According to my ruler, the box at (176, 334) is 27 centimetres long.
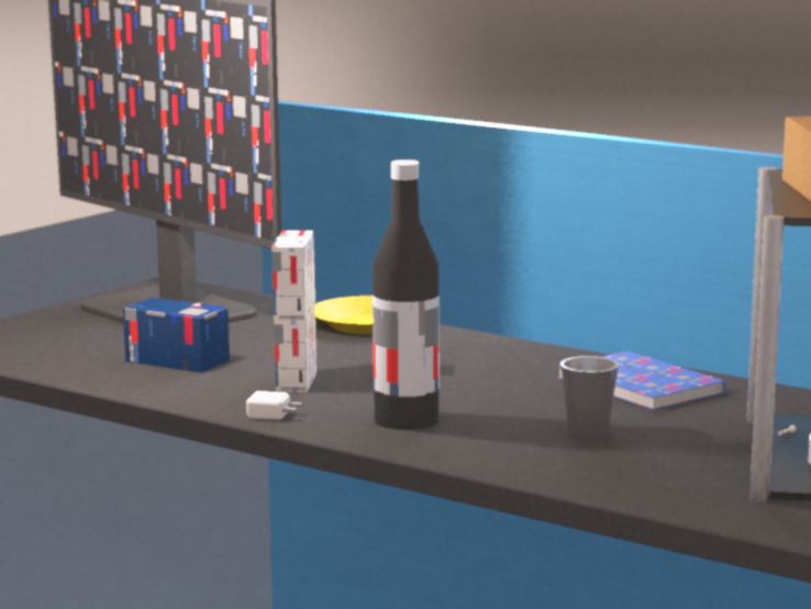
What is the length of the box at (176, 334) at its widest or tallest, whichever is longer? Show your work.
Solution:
Actual span = 27.0 cm (from the question)
There's nothing to calculate: the length is 27.0 cm.
